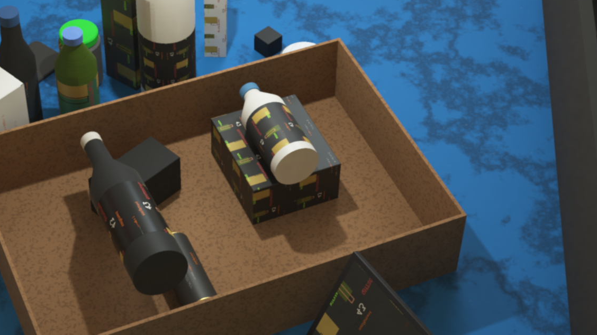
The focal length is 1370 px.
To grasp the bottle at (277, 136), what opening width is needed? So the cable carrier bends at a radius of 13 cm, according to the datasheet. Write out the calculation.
Distance from the camera ≈ 196.4 cm
Edges: (255, 144), (294, 119)
Span in pixels = √((294 − 255)² + (144 − 119)²) = 46 px
True span = distance from the camera × span in pixels / focal length = 196.4 × 46 / 1370 = 6.6 cm
